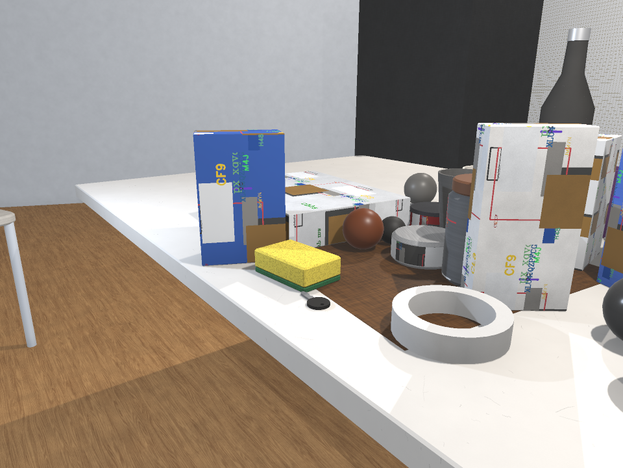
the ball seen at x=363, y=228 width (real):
2.1 inches
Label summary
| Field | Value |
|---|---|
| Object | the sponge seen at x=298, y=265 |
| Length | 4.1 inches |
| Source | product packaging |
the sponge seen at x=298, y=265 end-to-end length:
4.1 inches
